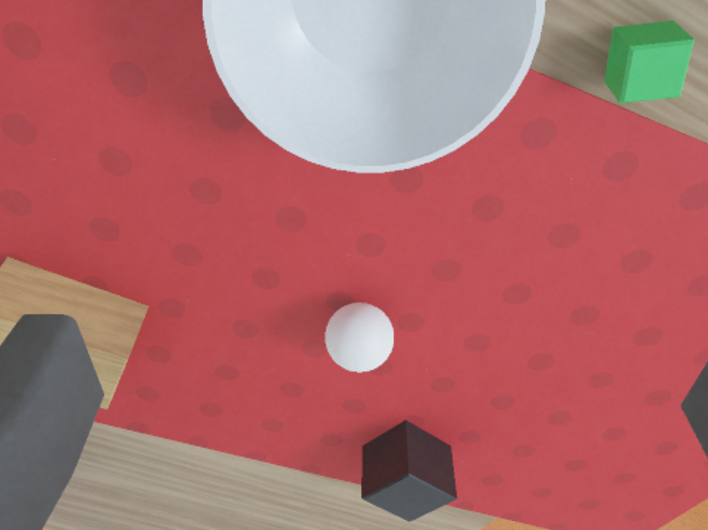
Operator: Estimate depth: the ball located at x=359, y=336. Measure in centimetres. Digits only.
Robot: 32.9
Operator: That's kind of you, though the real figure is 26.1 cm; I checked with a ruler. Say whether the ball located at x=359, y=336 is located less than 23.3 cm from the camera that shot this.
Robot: No.
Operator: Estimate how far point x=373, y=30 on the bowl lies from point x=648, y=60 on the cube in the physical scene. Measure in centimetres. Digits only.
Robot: 8.7
